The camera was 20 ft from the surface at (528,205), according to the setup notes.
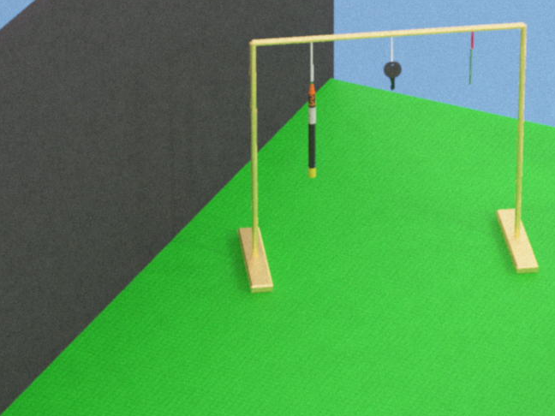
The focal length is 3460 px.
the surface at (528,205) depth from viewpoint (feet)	20
